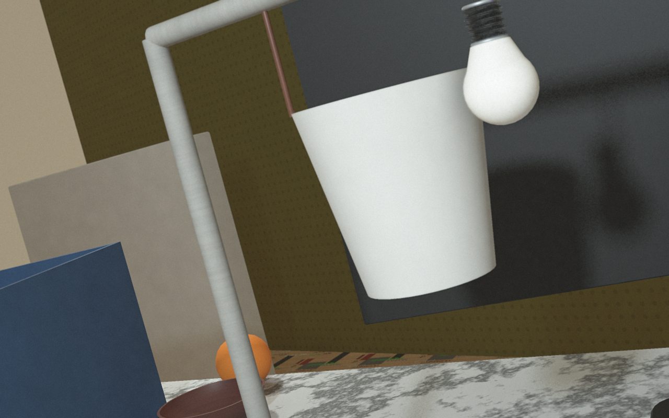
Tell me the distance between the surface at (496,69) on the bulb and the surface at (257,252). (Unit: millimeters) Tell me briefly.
Just about 4336 mm.
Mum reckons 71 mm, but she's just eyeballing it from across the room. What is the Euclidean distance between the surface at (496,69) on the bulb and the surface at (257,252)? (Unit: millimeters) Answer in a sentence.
It's about 4336 mm.
